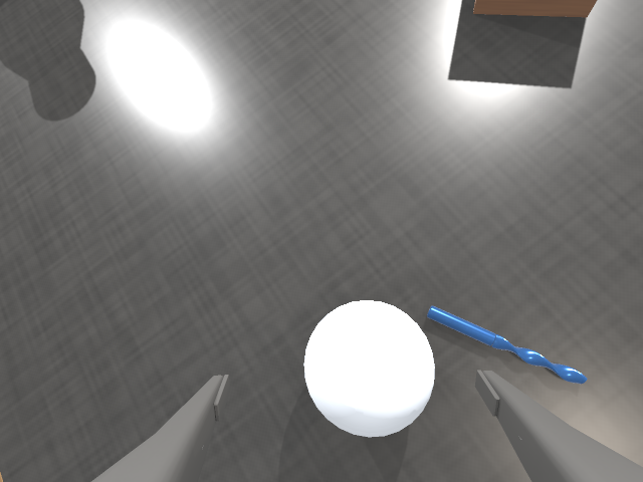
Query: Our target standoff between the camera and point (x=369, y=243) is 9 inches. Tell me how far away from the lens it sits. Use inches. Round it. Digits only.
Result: 8
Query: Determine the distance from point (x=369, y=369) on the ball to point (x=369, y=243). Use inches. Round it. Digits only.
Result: 3
